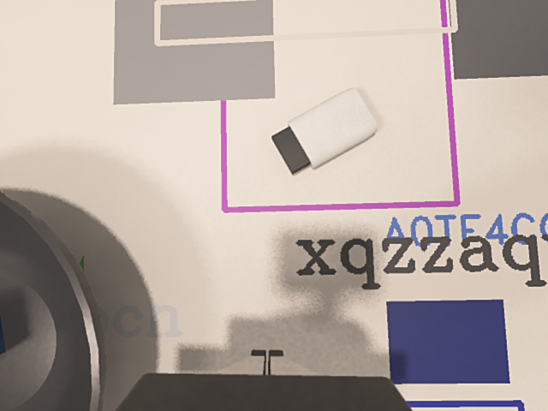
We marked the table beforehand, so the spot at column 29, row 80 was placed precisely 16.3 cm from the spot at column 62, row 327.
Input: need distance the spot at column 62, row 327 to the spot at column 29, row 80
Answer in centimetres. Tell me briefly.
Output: Straight line: 16.3 cm.
